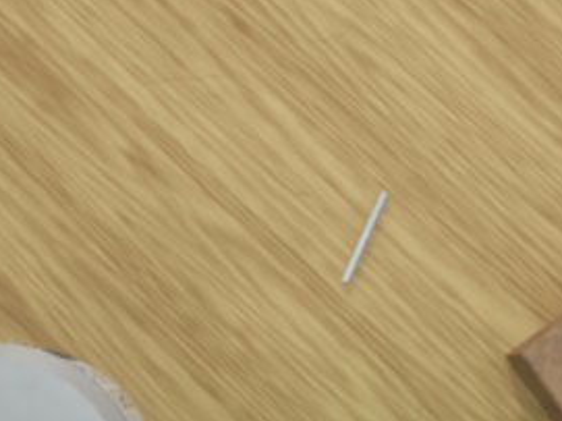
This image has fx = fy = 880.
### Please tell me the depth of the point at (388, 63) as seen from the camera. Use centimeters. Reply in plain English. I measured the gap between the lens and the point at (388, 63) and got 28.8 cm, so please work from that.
It's 28.8 cm, as stated.

